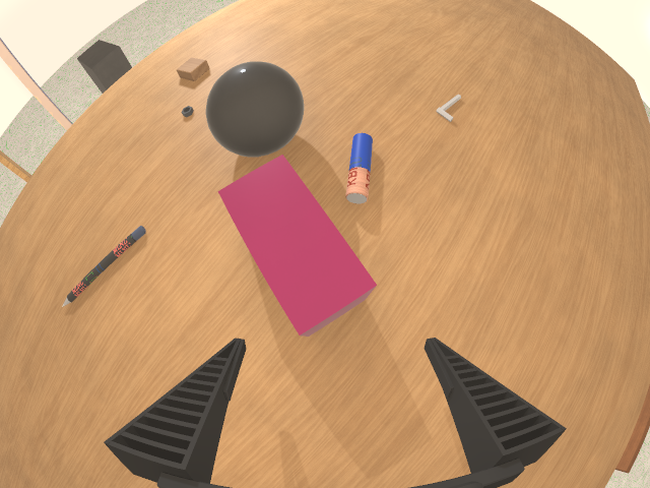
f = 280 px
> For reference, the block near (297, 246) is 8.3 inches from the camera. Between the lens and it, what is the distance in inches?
8.3 inches
